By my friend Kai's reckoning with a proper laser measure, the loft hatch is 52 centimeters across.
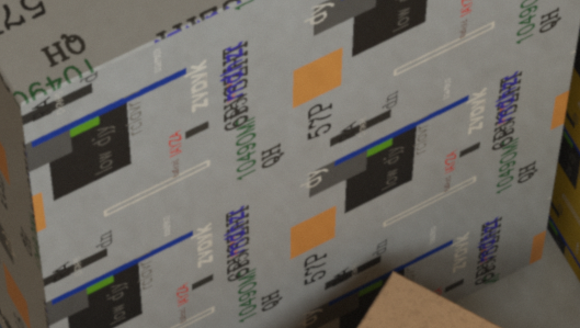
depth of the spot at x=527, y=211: 122 centimeters.
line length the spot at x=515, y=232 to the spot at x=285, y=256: 13 centimeters.
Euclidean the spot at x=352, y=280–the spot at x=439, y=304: 4 centimeters.
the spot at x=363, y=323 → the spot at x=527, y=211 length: 10 centimeters.
